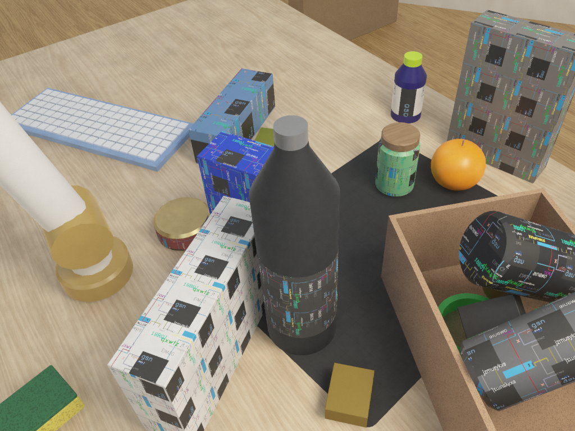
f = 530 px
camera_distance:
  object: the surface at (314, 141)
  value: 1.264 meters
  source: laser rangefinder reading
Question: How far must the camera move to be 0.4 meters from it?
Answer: It works out to 0.864 meters.

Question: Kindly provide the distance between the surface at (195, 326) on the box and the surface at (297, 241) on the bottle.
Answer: I get 0.173 meters.

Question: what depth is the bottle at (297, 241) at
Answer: 0.666 meters.

